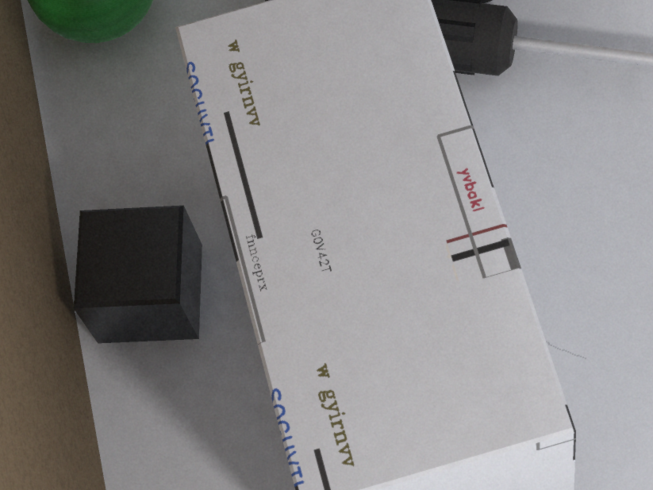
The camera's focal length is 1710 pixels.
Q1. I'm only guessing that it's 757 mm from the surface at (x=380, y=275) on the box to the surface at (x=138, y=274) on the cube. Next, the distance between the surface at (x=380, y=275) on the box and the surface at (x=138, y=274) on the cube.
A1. 85 mm

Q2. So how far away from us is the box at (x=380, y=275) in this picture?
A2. 372 mm

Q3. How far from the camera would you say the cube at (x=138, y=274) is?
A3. 434 mm

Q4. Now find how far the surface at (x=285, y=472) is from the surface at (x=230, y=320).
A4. 45 mm

